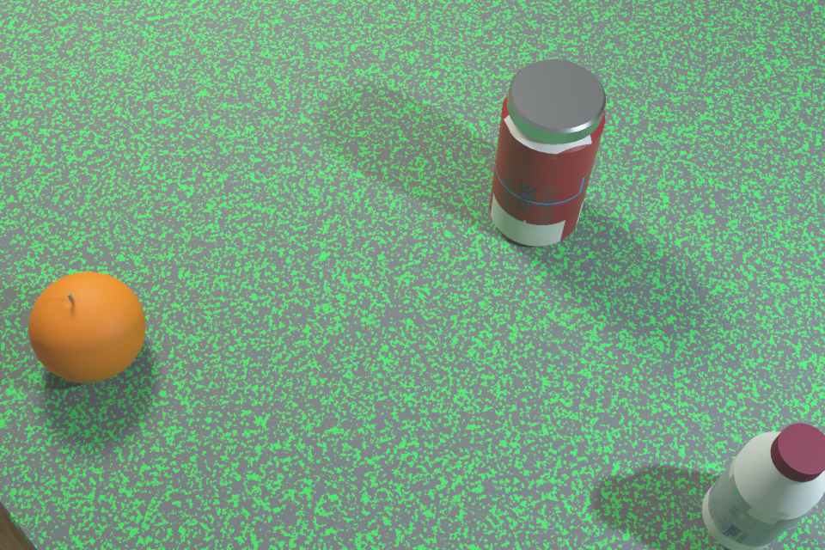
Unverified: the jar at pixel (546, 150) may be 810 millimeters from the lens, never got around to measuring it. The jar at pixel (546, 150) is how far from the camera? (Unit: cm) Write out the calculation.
True size ≈ 6.8 cm
Opposite edges: (498, 140), (593, 164)
Size in the image = √((593 − 498)² + (164 − 140)²) = 98 px
Focal length ≈ 970 px
Depth = focal length × true size / size in the image = 970 × 6.8 / 98 = 67.3 cm
